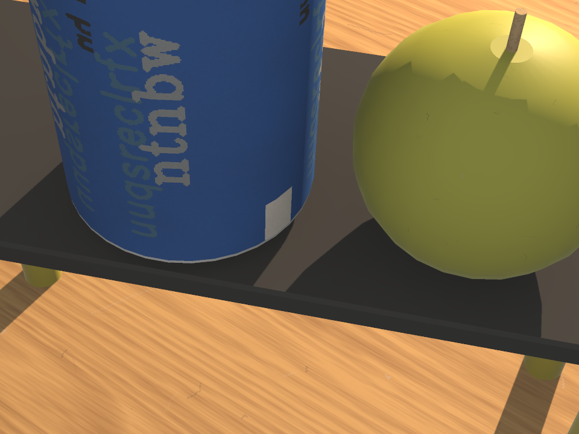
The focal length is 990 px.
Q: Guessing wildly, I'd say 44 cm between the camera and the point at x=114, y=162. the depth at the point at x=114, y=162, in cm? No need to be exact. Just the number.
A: 22
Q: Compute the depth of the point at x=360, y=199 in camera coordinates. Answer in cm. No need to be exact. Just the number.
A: 27
